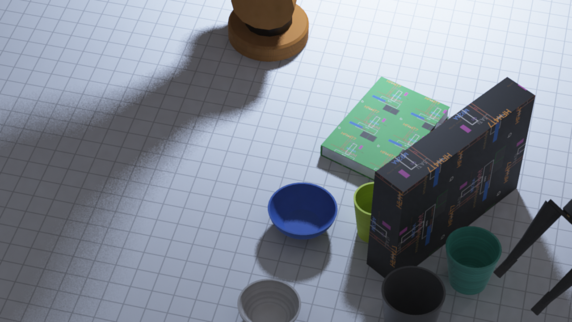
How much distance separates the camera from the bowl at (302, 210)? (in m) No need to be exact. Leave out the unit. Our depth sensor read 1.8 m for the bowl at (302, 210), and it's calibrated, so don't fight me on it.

1.8

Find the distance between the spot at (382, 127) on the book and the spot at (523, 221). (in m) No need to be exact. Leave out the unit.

0.2

